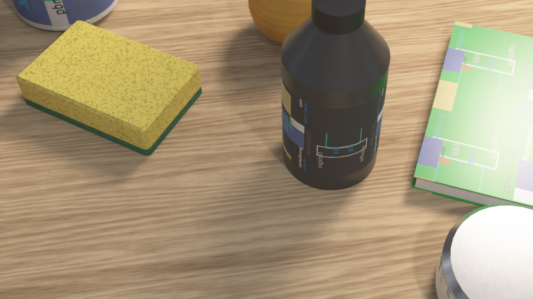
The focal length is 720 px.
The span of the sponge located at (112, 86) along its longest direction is 11.1 cm.
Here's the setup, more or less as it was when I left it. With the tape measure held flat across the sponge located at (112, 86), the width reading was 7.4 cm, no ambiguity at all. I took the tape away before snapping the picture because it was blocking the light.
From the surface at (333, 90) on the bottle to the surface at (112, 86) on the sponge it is 17.5 cm.
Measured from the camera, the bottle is 40.6 cm away.
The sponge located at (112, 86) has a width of 7.4 cm.
